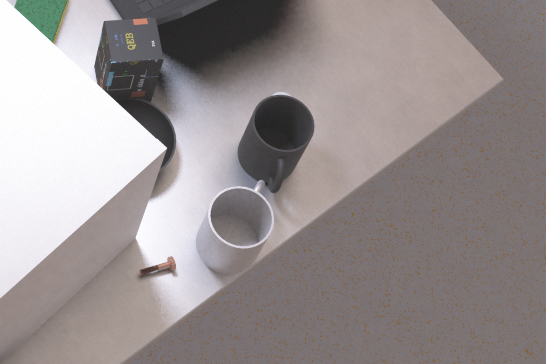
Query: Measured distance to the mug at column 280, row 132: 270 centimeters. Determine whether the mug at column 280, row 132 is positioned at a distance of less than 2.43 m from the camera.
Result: No
